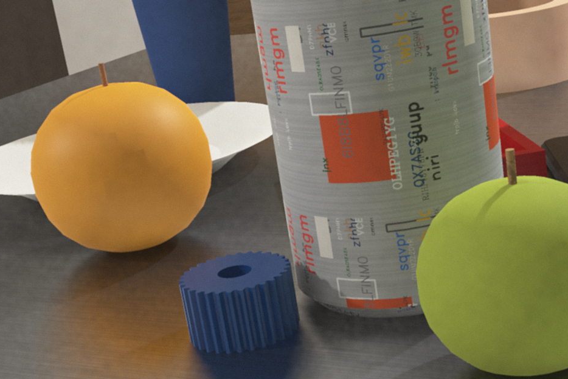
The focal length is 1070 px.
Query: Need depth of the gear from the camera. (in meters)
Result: 0.358 m
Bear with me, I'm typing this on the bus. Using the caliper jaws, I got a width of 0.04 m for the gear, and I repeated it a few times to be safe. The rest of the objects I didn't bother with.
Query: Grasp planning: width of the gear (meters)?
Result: 0.04 m
